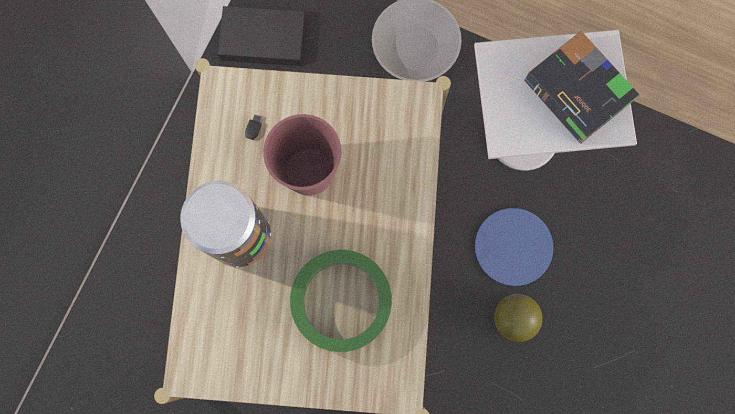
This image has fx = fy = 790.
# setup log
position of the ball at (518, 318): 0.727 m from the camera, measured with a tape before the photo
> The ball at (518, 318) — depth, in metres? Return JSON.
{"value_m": 0.727}
